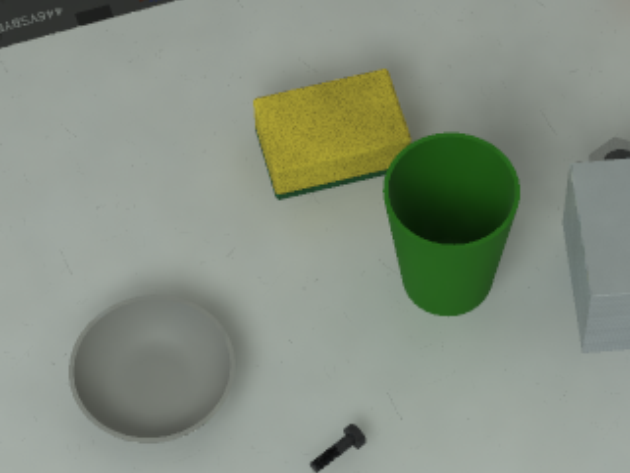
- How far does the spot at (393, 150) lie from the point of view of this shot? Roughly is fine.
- About 5 feet.
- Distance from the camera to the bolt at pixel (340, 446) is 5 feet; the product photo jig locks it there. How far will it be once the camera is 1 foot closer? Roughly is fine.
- It works out to 4 feet.
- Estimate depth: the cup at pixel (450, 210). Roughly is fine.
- 5 feet.
